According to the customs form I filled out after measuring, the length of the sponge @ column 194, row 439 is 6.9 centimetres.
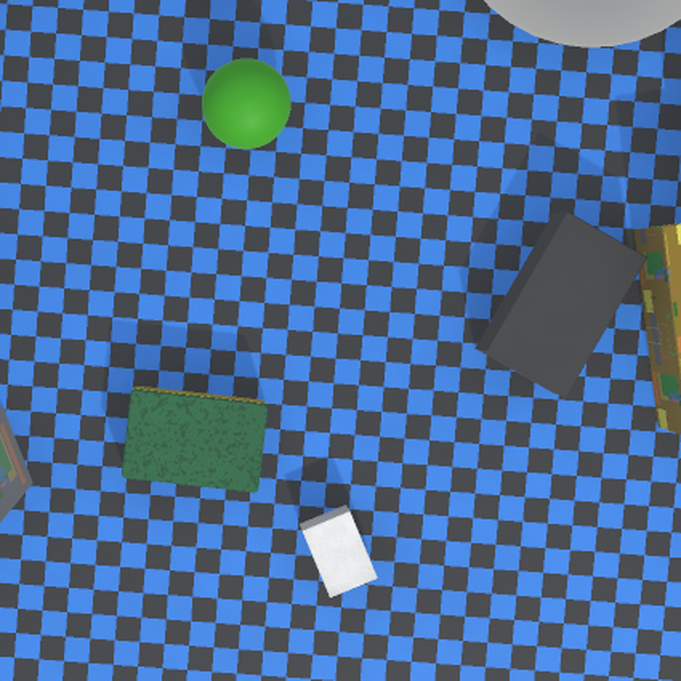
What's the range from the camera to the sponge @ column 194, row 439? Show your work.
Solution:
Actual span ≈ 6.9 cm, as given
Edge pixels: (127, 431), (263, 446)
Span in the image = √((263 − 127)² + (446 − 431)²) = 137 px
Focal length ≈ 1700 px
Distance from the camera = focal length × actual span / span in the image = 1700 × 6.9 / 137 = 85.6 cm
